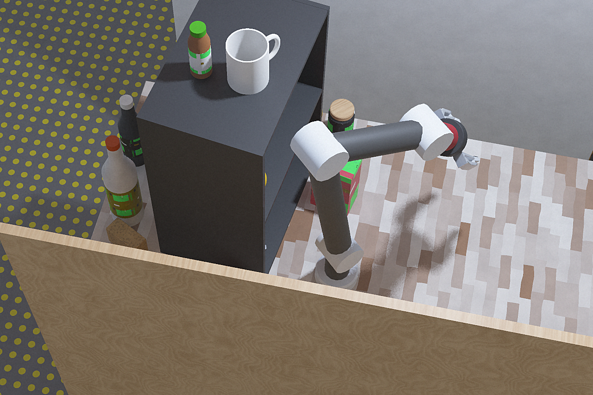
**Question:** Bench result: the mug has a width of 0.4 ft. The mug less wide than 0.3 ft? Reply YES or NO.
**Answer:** NO

